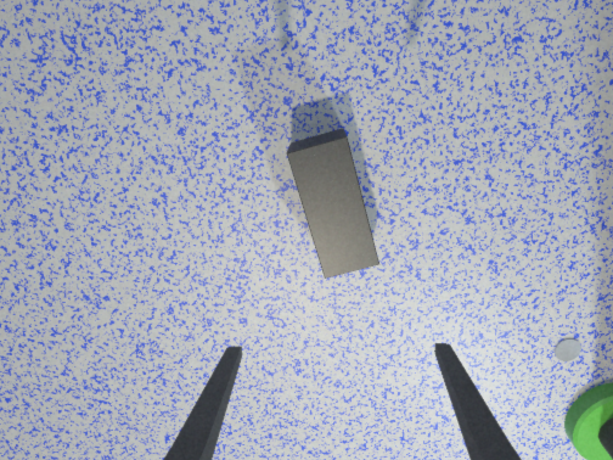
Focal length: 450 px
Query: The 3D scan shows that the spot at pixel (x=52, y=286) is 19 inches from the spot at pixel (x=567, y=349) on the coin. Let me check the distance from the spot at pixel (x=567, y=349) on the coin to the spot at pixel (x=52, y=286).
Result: Straight line: 19 inches.
